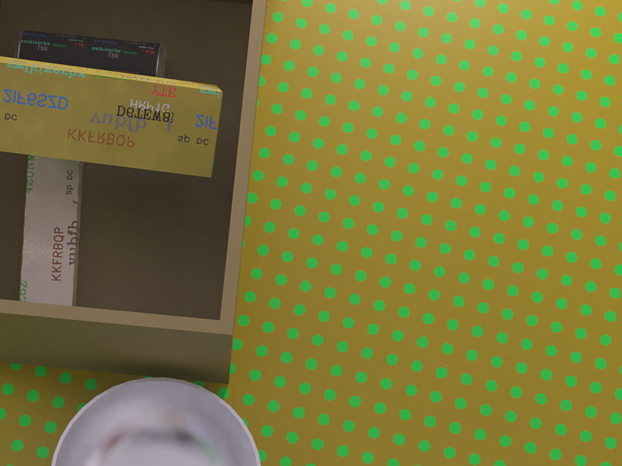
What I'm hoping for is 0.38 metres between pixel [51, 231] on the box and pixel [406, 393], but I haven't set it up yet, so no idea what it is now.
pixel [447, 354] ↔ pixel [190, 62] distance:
0.36 metres
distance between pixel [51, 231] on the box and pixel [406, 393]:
0.35 metres
